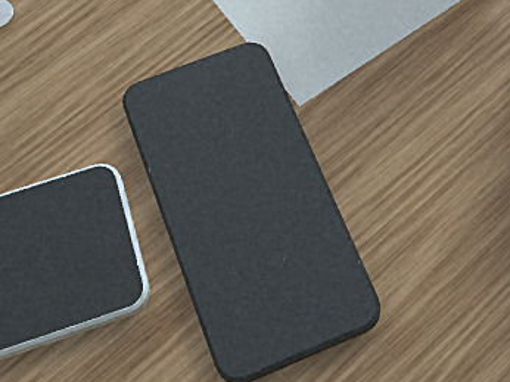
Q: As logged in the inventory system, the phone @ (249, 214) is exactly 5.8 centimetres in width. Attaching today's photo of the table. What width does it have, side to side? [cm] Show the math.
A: Real size ~ 5.8 cm (given)
No estimate is needed, so the answer is 5.8 cm.
